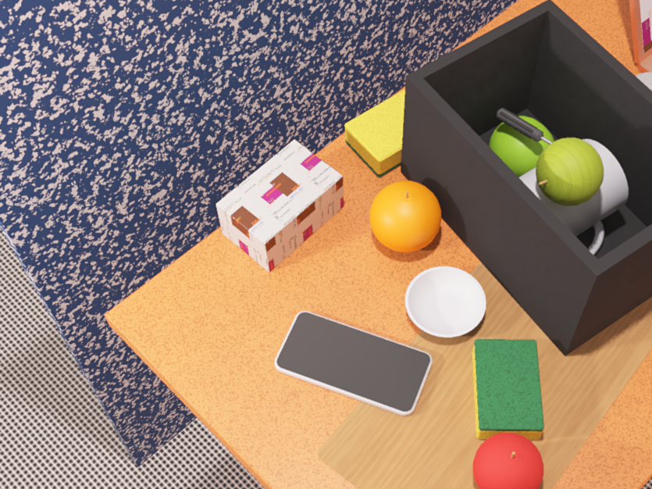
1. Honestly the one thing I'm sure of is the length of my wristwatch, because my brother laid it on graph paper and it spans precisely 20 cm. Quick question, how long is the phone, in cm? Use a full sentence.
Along its longest axis, the phone measures 15.6 centimeters.
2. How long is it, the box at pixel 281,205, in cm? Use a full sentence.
Along its longest axis, the box at pixel 281,205 measures 13.6 centimeters.
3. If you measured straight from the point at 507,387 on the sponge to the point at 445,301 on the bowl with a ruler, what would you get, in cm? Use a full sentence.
The Euclidean distance from the point at 507,387 on the sponge to the point at 445,301 on the bowl measures 13 centimeters.
